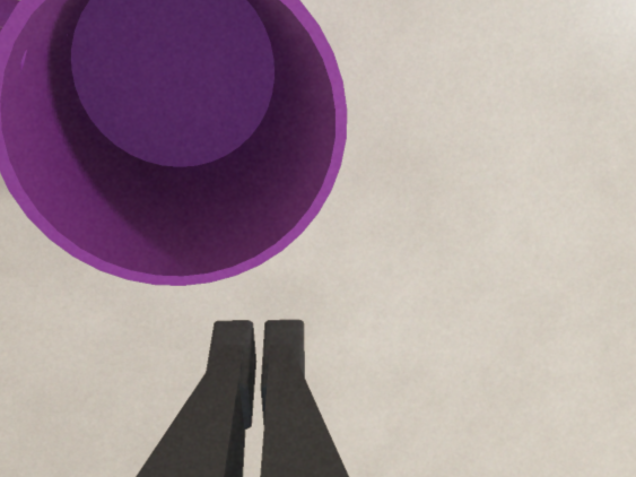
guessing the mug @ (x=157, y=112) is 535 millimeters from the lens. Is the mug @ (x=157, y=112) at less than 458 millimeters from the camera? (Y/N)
Y.
